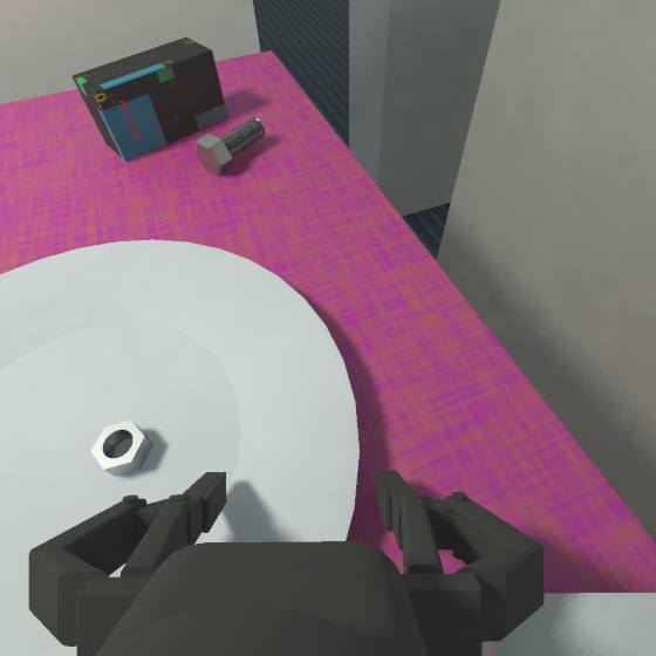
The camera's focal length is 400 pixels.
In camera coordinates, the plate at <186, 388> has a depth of 20 cm.
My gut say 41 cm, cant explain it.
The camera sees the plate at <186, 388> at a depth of 20 cm.
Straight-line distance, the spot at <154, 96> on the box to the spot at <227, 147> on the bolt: 7 cm.
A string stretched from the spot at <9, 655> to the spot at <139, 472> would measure 7 cm.
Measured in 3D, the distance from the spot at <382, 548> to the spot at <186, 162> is 30 cm.
